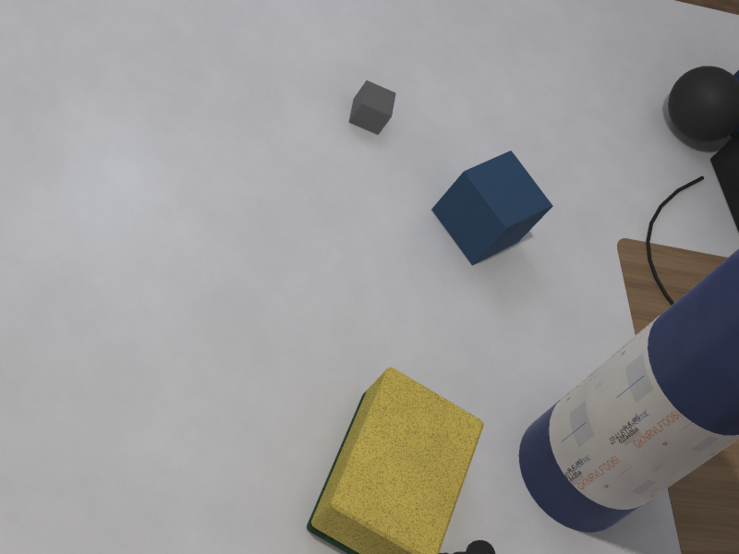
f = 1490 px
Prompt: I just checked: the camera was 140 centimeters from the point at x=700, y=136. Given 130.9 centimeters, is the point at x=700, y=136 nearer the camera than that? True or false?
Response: False.

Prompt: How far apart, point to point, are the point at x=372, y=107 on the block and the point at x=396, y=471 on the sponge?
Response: 33.9 centimeters.

